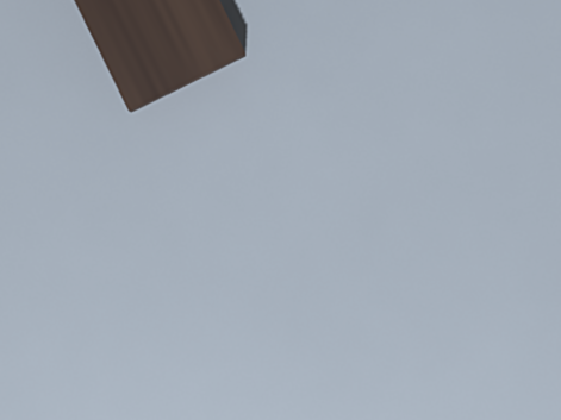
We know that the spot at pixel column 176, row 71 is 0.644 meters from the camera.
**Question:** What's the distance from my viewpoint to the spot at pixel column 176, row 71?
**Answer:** 0.644 meters

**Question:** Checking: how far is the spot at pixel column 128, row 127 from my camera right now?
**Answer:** about 0.661 meters

